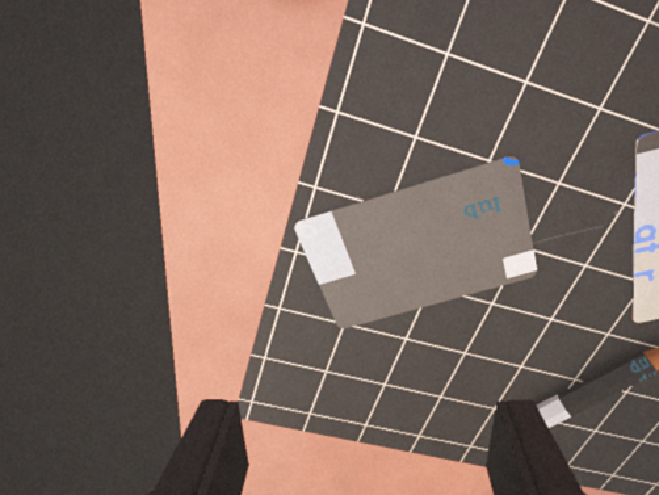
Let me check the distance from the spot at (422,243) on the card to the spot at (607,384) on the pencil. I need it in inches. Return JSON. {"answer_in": 4.4}
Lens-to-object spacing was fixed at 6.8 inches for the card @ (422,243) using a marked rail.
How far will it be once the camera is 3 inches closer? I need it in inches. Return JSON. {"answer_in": 3.8}
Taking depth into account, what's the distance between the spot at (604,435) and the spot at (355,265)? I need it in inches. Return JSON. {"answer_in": 6.5}
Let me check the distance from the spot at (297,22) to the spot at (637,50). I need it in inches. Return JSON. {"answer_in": 4.3}
